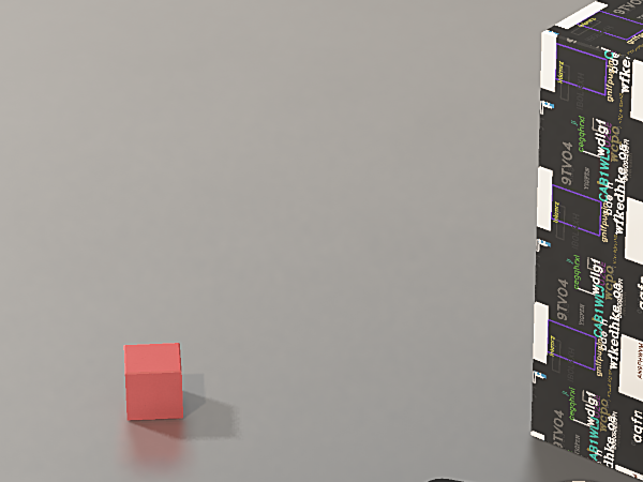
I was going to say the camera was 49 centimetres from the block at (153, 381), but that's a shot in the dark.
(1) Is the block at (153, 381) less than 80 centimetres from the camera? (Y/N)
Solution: N
